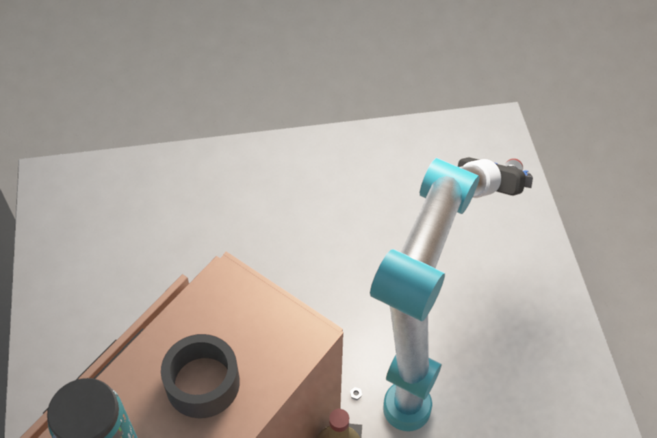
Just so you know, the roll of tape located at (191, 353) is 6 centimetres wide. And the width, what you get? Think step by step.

Physical size = 6.0 cm (given)
There's nothing to calculate: the width is 6.0 cm.
